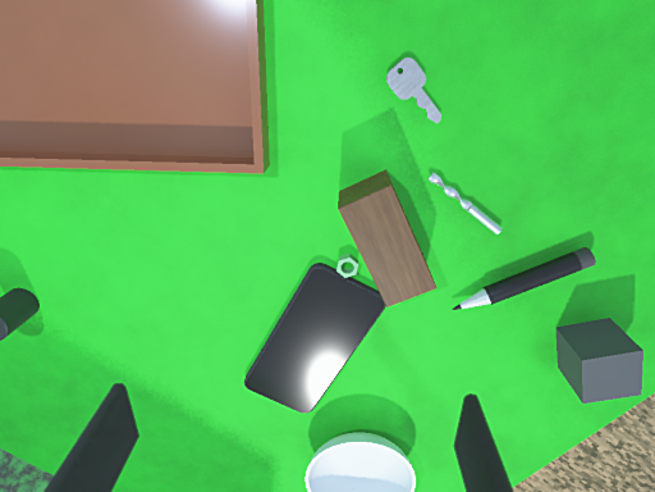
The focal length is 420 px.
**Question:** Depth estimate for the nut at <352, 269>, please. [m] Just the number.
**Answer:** 0.341

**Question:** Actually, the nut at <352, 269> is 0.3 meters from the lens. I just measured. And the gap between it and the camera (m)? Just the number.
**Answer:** 0.3

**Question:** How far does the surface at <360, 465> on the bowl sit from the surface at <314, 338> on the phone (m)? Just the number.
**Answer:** 0.146

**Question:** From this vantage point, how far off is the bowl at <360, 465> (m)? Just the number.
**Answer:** 0.379

